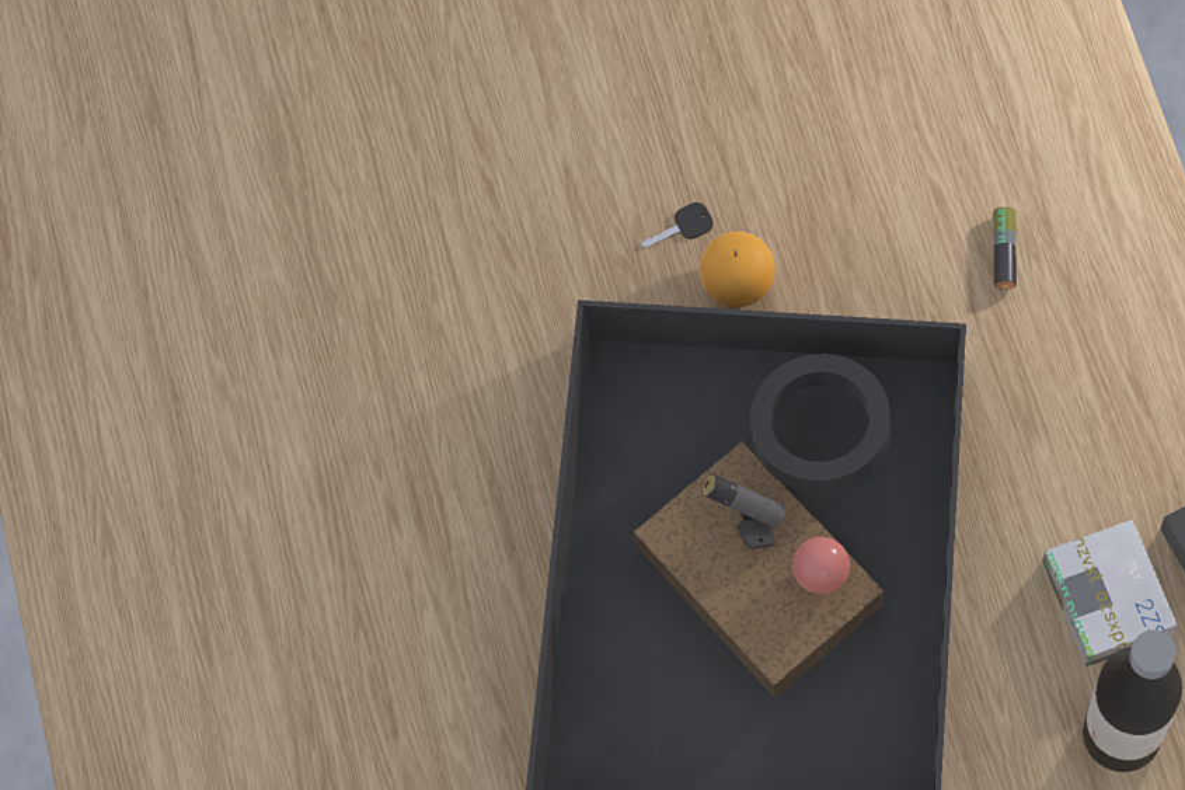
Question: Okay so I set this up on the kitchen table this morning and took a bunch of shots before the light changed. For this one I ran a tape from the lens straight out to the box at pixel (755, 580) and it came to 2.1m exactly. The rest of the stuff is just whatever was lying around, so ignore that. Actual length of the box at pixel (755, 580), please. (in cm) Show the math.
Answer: Depth ≈ 210.0 cm (given)
Opposite edges: (686, 488), (832, 648)
Span in the image = √((832 − 686)² + (648 − 488)²) = 217 px
Focal length ≈ 2830 px
Actual span = depth × span in the image / focal length = 210.0 × 217 / 2830 = 16.1 cm
